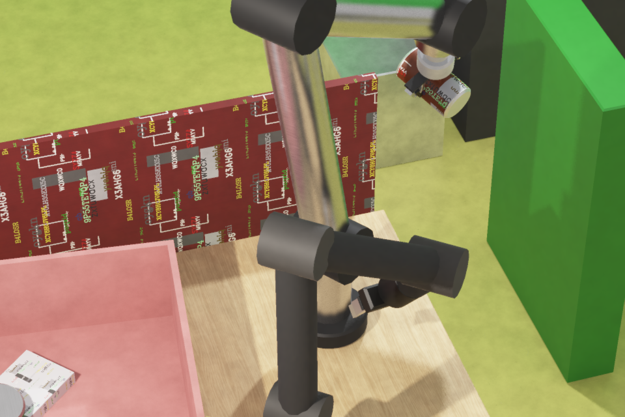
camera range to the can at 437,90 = 3.1 metres
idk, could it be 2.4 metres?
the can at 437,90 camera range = 3.1 metres
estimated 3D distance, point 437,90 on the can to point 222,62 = 2.3 metres
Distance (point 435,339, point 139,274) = 0.5 metres
